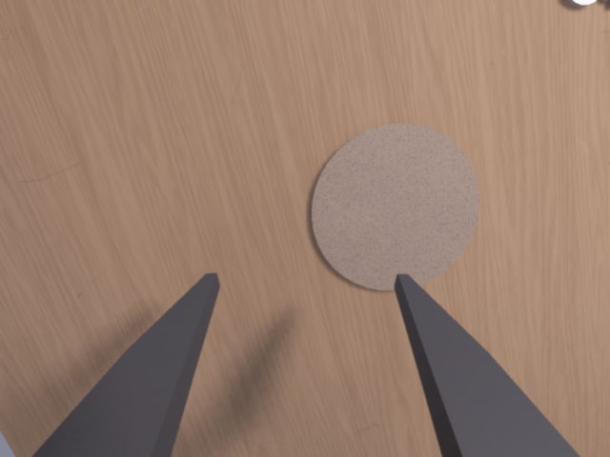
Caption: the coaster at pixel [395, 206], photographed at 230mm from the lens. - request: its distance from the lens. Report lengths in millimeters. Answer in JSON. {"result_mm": 230}
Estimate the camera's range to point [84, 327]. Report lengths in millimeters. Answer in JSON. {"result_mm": 250}
